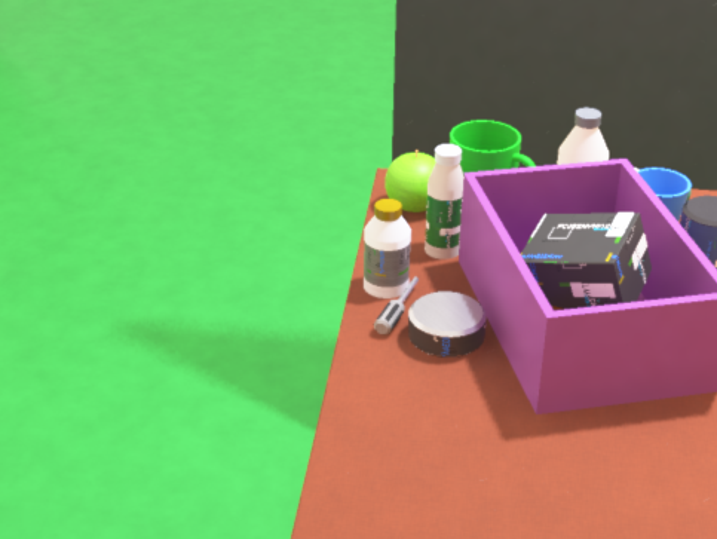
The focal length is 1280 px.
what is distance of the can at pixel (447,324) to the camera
1.37 metres
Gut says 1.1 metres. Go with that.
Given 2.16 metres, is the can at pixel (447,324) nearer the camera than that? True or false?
true
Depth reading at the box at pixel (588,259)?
1.32 metres
